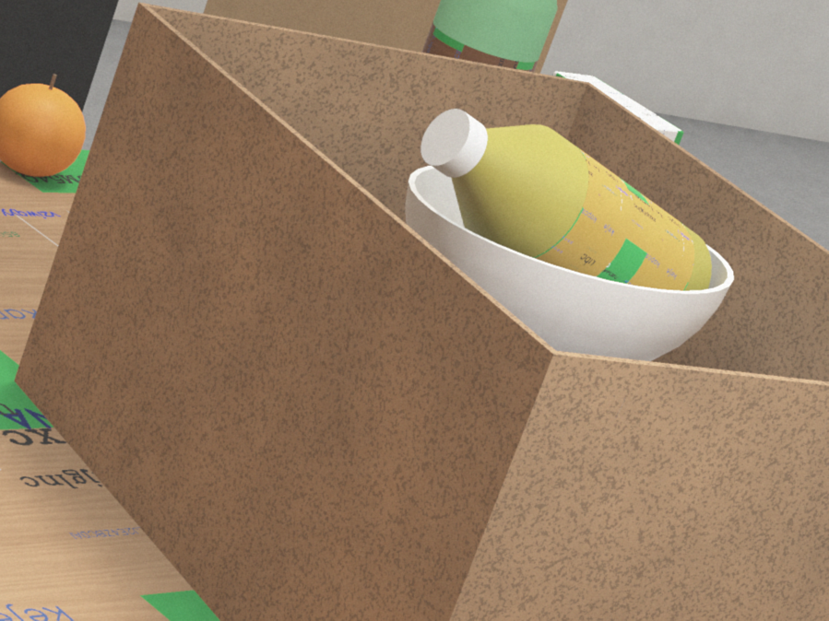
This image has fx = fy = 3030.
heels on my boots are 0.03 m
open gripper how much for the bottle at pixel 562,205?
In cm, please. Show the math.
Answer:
Depth: about 145.8 cm
Opposite edges: (545, 262), (588, 155)
Apparent span = sqrt((588 - 545)^2 + (262 - 155)^2) = 115 px
Actual span = depth * apparent span / focal length = 145.8 * 115 / 3030 = 5.5 cm
